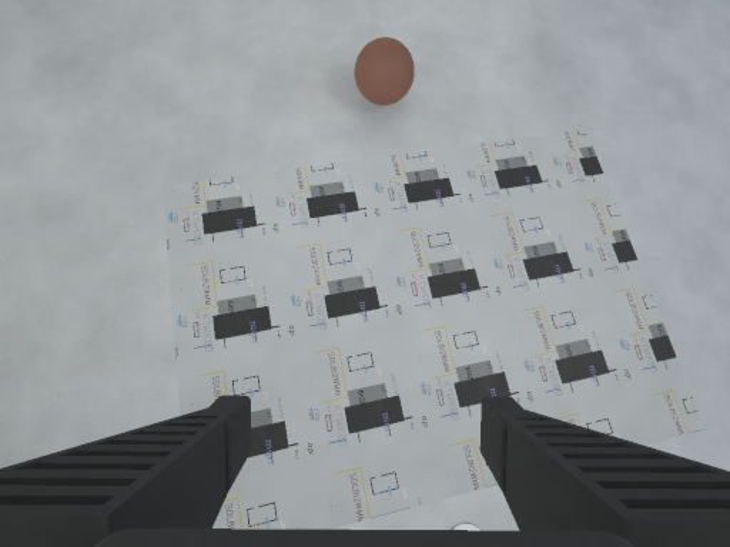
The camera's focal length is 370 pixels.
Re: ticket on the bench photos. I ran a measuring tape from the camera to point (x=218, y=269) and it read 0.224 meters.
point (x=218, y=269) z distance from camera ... 0.224 meters
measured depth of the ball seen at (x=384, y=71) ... 0.23 meters
